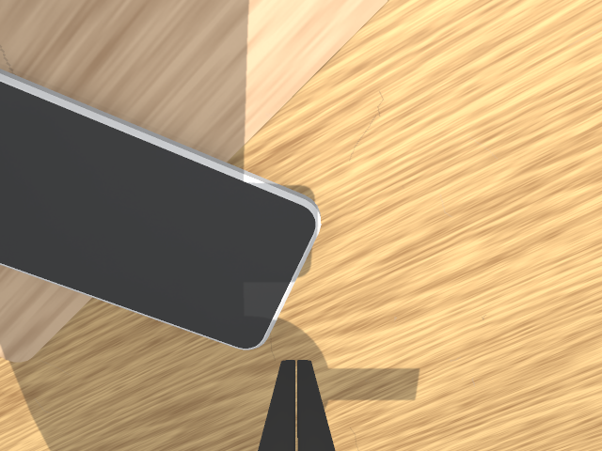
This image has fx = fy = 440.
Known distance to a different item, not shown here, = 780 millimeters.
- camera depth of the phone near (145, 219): 160 millimeters
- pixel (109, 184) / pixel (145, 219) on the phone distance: 17 millimeters
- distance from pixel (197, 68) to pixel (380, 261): 99 millimeters
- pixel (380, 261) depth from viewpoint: 177 millimeters
